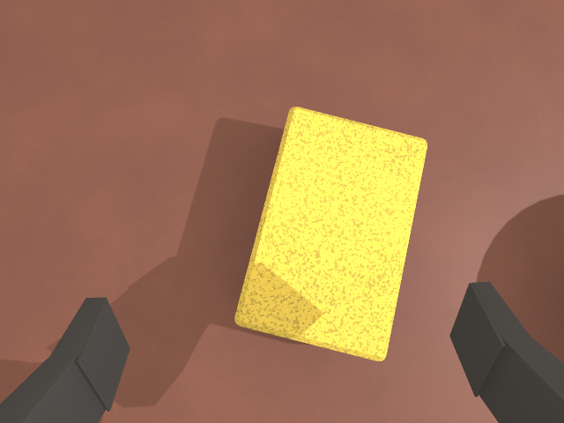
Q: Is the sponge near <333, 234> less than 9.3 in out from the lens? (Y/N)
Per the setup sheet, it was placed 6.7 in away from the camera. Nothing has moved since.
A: Y
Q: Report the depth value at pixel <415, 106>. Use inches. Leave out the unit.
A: 8.5
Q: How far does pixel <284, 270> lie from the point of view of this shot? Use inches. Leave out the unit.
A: 6.6
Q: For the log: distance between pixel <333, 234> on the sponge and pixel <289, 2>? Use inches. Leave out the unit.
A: 5.5
